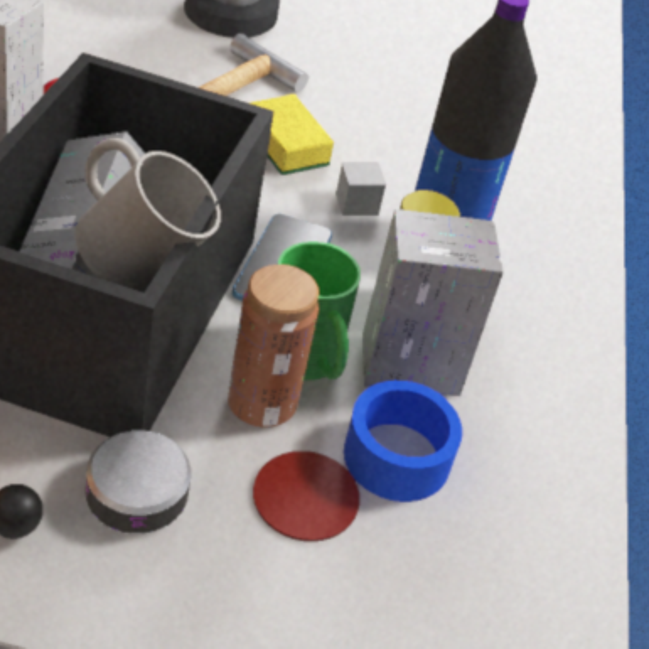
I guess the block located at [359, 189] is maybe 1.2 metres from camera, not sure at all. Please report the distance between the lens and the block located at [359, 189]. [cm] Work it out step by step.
Actual span ~ 5.2 cm
Edges: (337, 188), (385, 188)
Span in the image = 385 - 337 = 48 px
Focal length ~ 1190 px
Depth = focal length * actual span / span in the image = 1190 * 5.2 / 48 = 128.9 cm
